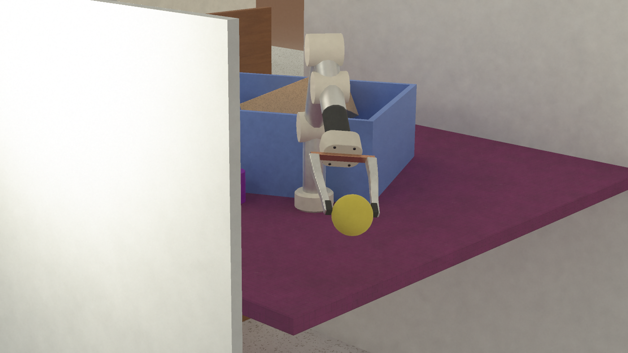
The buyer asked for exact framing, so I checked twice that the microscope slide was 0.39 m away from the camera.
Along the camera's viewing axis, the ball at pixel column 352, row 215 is 1.6 m out.
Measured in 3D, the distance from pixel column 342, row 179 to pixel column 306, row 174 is 0.1 m.
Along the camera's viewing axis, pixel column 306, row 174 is 2 m out.
